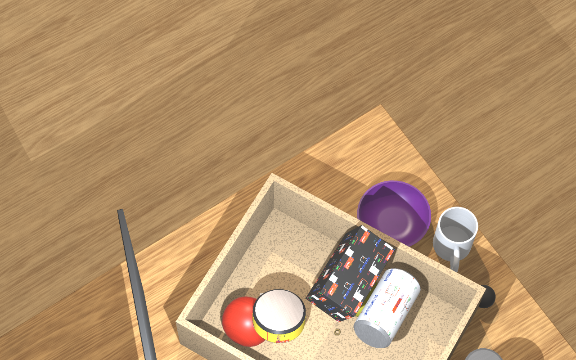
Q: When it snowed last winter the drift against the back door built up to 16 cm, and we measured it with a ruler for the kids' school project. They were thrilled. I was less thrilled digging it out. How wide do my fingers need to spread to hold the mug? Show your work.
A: Depth: about 232.5 cm
Opposite edges: (435, 230), (472, 244)
Apparent size = sqrt((472 - 435)^2 + (244 - 230)^2) = 40 px
Focal length: about 1400 px
Physical size = depth * apparent size / focal length = 232.5 * 40 / 1400 = 6.6 cm
